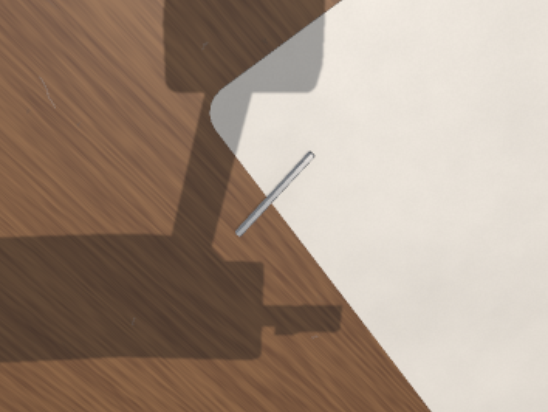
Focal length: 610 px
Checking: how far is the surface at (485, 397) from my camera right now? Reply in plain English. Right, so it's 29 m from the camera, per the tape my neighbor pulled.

29 m can't be right. It looks like about 29 centimetres.

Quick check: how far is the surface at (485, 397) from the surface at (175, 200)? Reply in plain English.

Looks like 17 centimetres.

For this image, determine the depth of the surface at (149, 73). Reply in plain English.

Approximately 22 centimetres.

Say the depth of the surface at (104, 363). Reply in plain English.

27 centimetres or so.

